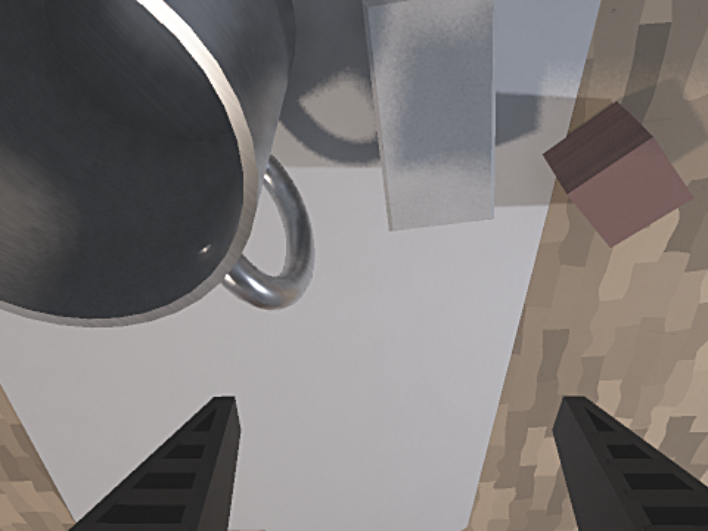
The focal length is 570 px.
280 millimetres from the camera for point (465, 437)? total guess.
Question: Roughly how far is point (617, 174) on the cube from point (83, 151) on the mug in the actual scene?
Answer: 186 millimetres.

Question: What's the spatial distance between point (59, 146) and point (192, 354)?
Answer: 145 millimetres.

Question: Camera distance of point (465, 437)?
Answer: 345 millimetres.

